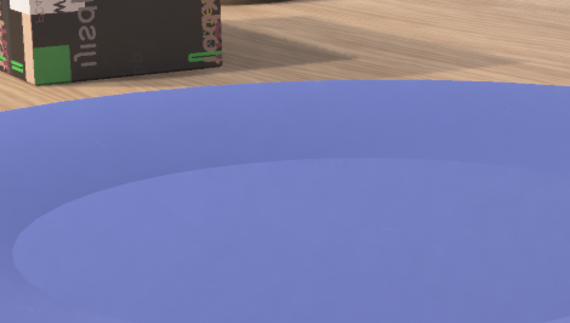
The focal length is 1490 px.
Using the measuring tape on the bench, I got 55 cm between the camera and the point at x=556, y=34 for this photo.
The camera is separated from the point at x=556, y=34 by 55 cm.
